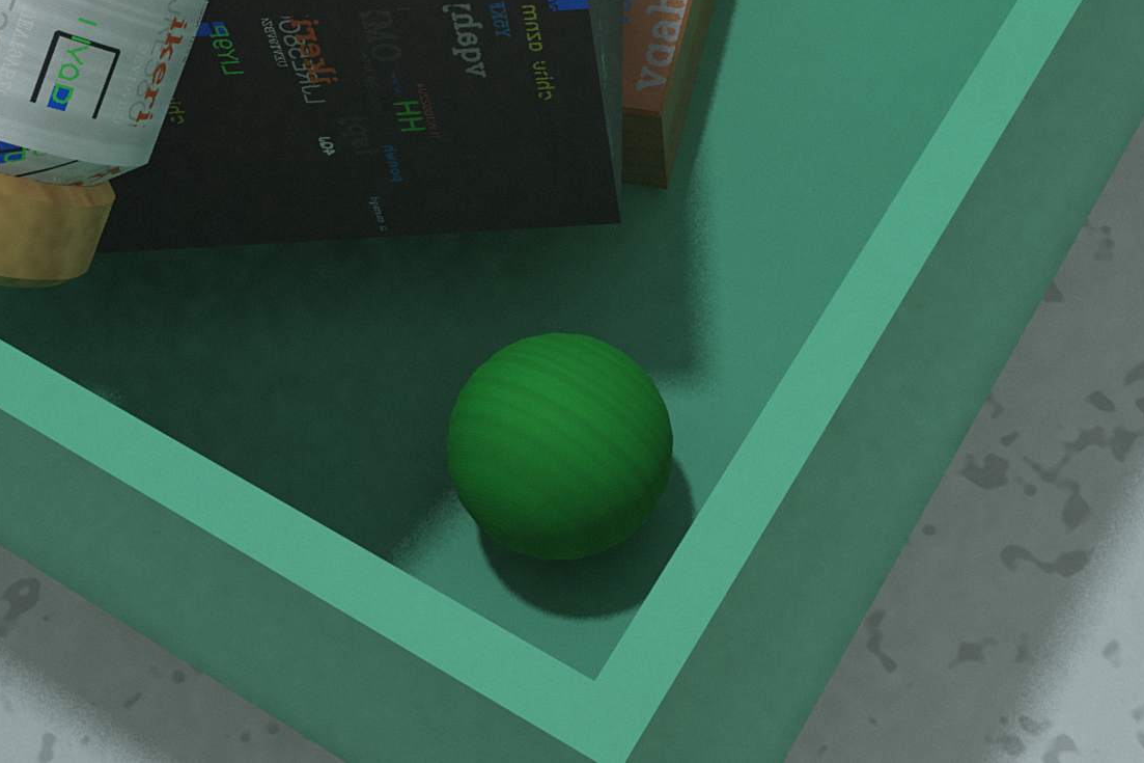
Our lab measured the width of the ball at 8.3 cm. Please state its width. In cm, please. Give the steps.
True span = 8.3 cm, as given
Answer: 8.3 cm
